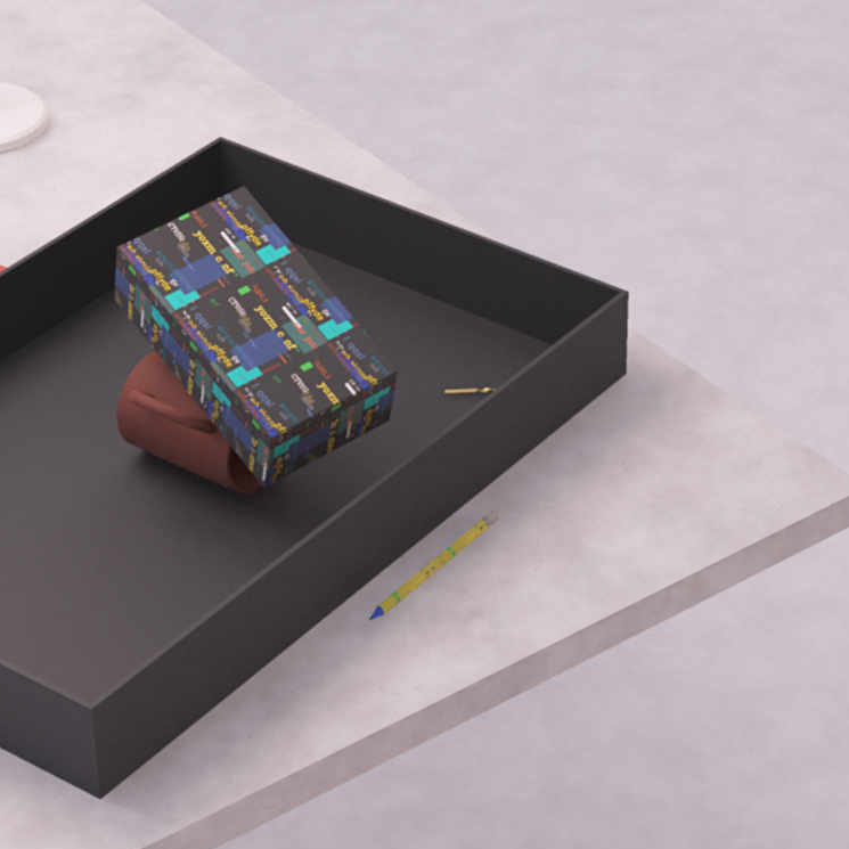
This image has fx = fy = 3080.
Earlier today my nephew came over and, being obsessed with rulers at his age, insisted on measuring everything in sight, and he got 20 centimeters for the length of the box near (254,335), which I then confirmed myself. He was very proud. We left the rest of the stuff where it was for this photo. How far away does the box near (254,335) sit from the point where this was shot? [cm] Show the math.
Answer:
Real size ≈ 20.0 cm (from the question)
Edges: (167, 224), (343, 445)
Apparent size = √((343 - 167)² + (445 - 224)²) = 283 px
Depth = focal length · real size / apparent size = 3080 · 20.0 / 283 = 217.7 cm
